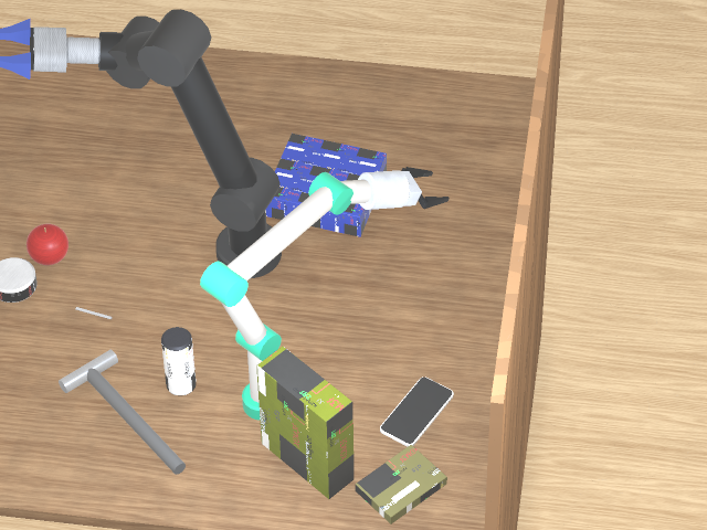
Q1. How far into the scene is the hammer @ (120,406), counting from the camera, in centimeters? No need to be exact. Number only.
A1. 442

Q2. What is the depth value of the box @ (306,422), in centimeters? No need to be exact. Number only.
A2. 421

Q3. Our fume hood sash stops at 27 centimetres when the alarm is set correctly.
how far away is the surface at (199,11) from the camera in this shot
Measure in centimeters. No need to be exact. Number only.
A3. 628

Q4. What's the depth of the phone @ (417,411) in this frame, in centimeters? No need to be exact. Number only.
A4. 443

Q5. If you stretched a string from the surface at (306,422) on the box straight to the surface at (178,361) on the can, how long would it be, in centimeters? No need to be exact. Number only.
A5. 30

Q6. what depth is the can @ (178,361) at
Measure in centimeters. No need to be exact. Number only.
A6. 439

